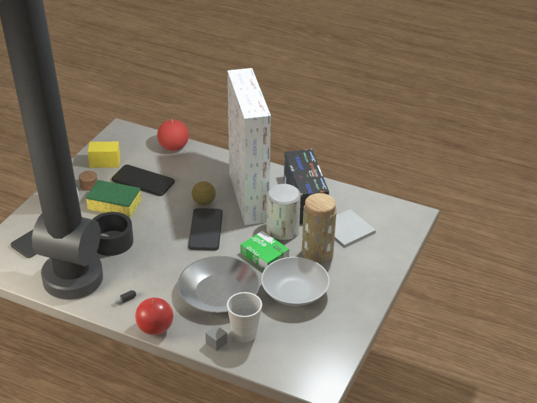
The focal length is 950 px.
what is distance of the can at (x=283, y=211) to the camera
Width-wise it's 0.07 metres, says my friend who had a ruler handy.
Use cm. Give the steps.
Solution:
Physical size = 7.0 cm, as given
Endpoints: (267, 211), (299, 212)
Size in pixels = √((299 - 267)² + (212 - 211)²) = 32 px
Depth = focal length × physical size / size in pixels = 950 × 7.0 / 32 = 207.8 cm
